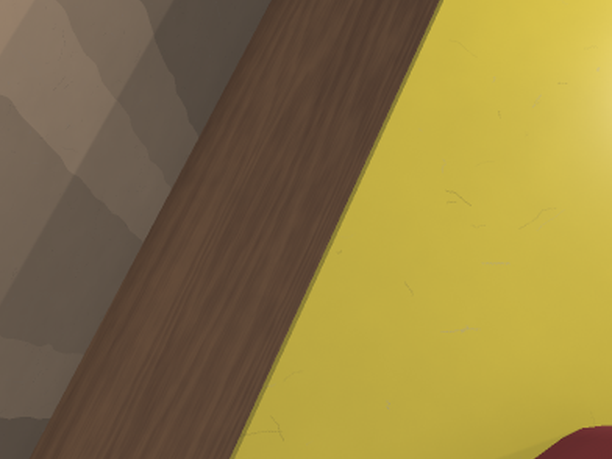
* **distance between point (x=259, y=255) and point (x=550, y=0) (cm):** 71
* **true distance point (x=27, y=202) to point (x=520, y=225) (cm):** 53
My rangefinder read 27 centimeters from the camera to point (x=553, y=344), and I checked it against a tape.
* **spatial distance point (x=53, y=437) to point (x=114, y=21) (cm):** 59
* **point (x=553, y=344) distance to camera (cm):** 27
